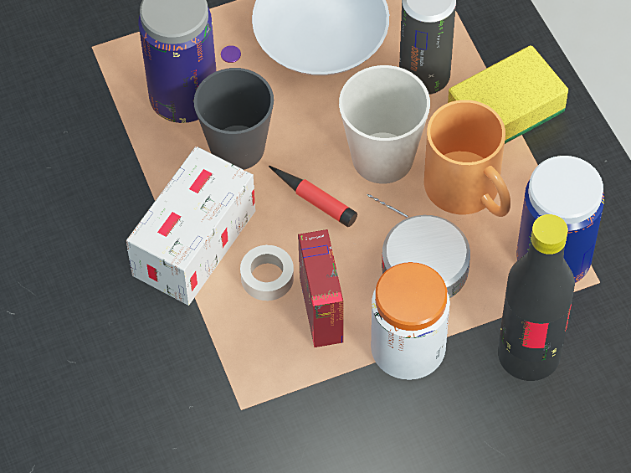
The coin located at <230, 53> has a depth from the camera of 7 ft.
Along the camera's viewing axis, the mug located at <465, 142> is 6.8 ft out.
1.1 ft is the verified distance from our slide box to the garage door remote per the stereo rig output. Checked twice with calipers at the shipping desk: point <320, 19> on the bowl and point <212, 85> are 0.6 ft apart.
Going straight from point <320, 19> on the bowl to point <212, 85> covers 0.6 ft.
